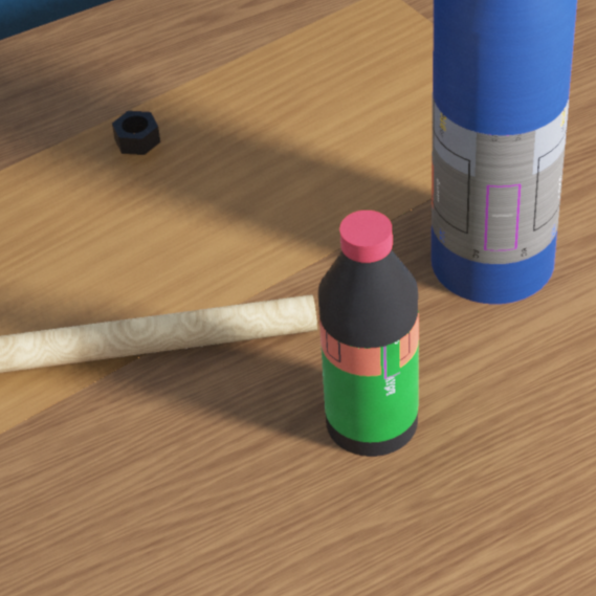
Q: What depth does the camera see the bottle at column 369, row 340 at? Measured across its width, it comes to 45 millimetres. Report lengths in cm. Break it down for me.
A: Actual size ≈ 4.5 cm, as given
Opposite edges: (321, 333), (417, 333)
Apparent size = 417 − 321 = 96 px
Focal length ≈ 1620 px
Distance = focal length × actual size ÷ apparent size = 1620 × 4.5 ÷ 96 = 75.9 cm
